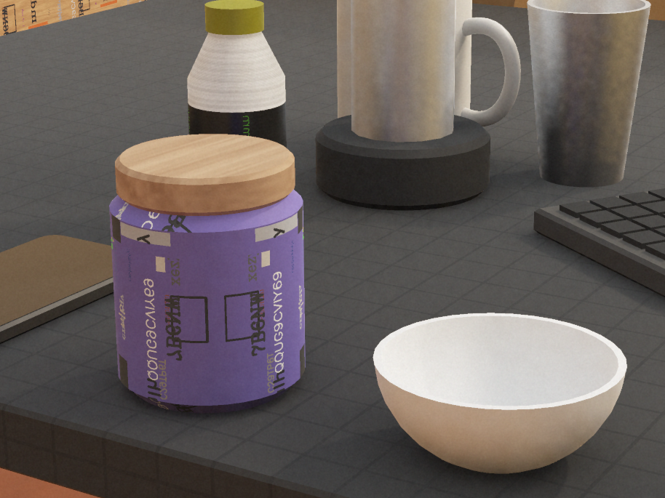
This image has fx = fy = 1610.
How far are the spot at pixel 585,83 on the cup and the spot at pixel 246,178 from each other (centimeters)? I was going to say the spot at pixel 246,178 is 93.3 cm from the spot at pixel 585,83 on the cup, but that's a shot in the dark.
35.5
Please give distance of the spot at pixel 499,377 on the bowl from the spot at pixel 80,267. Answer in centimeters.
24.4
